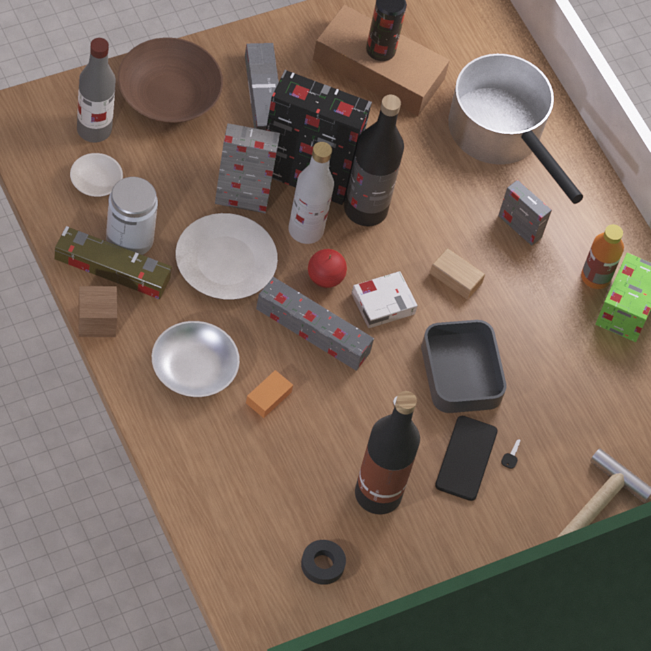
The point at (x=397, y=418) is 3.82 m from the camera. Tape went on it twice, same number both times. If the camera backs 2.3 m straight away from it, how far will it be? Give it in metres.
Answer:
That would be 6.12 m.
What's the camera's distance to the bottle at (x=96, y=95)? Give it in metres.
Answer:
The depth is 4.25 m.
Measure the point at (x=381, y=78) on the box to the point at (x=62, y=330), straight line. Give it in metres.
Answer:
Straight line: 1.19 m.
